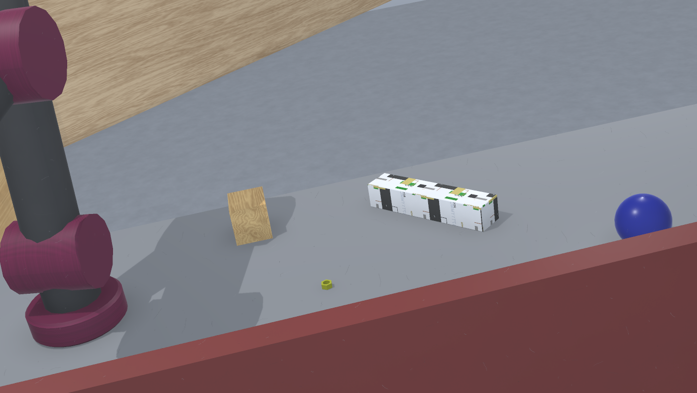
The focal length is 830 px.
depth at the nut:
103 centimeters
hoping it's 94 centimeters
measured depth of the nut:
103 centimeters
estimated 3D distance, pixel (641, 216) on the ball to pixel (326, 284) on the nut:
39 centimeters
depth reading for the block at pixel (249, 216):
116 centimeters
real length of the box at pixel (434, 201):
20 centimeters
